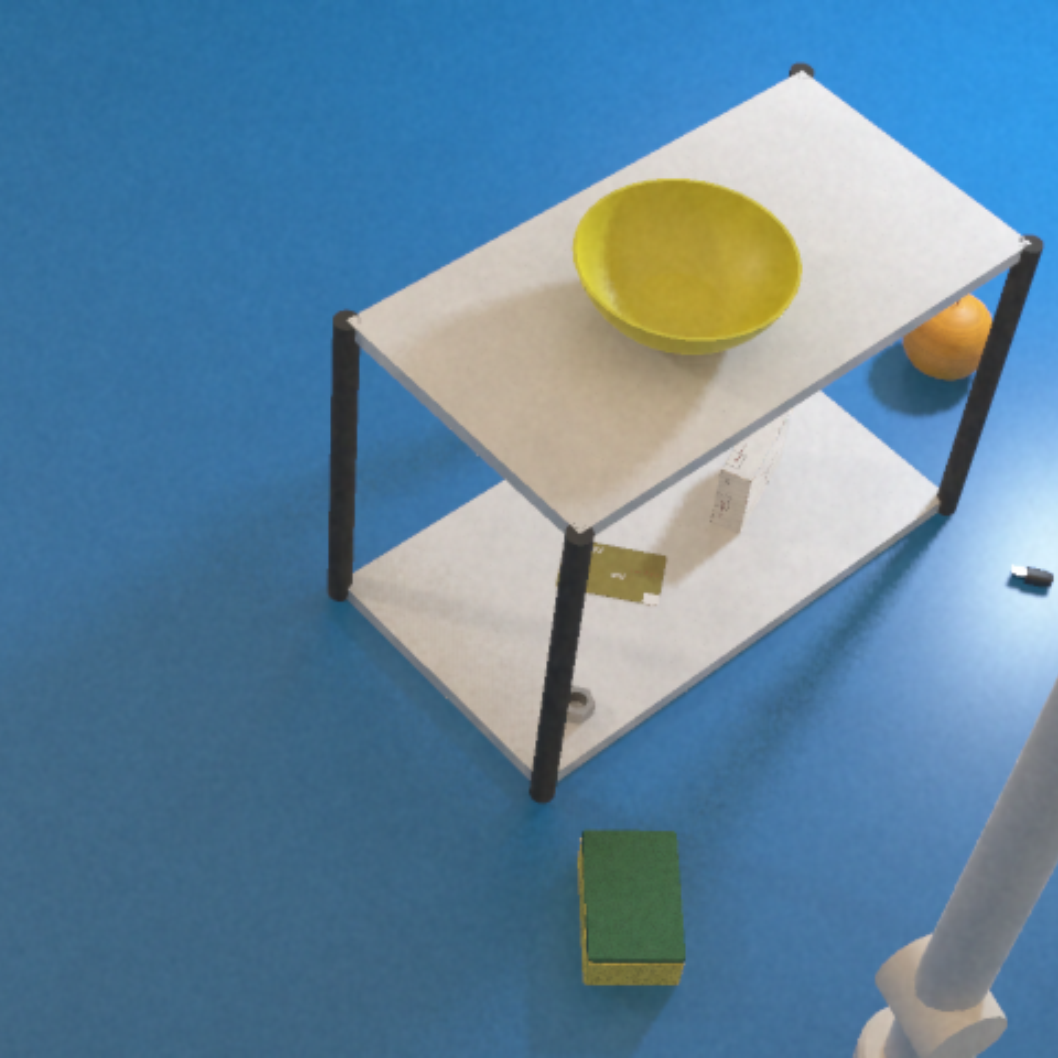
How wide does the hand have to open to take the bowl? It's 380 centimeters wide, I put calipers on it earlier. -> I think there's been a mix-up: it looks like 16 centimeters, not 380 centimeters.
